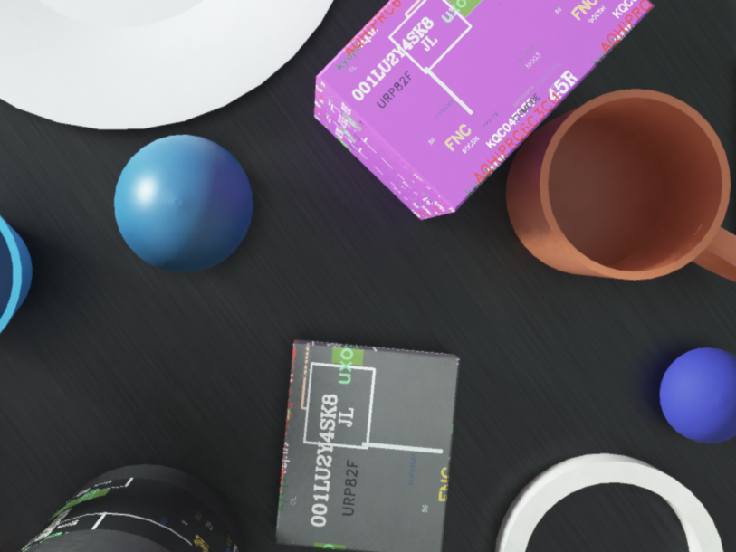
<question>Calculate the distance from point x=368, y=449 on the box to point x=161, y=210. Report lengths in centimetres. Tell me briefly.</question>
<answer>Somewhere around 13.1 centimeters.</answer>
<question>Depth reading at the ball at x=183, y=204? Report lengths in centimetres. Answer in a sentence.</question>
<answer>The depth is 61.3 centimeters.</answer>
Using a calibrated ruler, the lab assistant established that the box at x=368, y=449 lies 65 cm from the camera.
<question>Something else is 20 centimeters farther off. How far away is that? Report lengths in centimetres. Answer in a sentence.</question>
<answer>That would be 85 centimeters.</answer>
